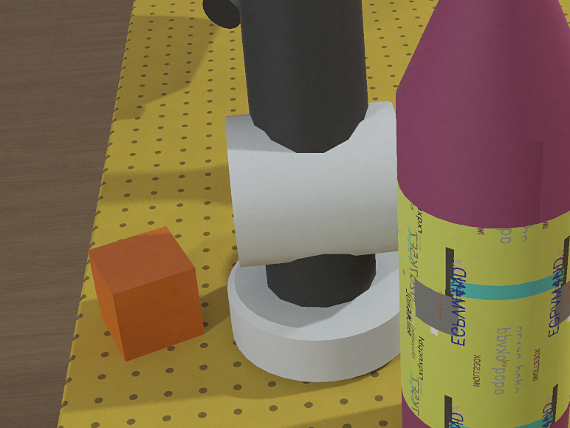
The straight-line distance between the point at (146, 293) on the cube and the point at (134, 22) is 0.44 m.
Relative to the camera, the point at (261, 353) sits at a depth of 0.57 m.
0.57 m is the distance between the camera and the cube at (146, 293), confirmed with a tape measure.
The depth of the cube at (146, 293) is 0.57 m.
